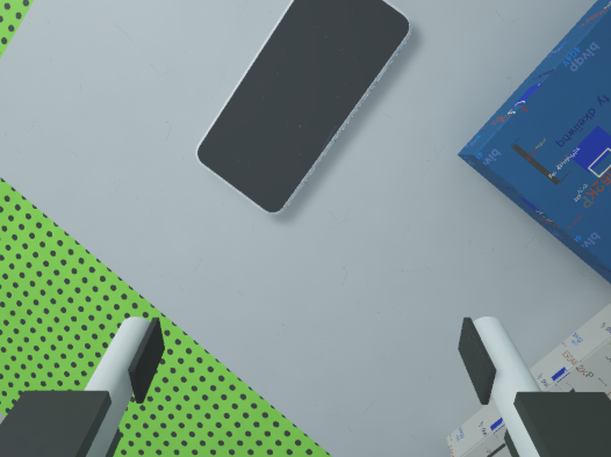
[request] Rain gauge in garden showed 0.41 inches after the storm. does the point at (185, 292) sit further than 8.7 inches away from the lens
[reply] Yes
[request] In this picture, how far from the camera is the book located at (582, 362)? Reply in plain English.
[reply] Estimated at 11.2 inches.
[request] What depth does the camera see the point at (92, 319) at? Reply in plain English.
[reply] Estimated at 14.2 inches.
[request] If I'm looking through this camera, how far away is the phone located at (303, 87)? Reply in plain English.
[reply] 11.8 inches.
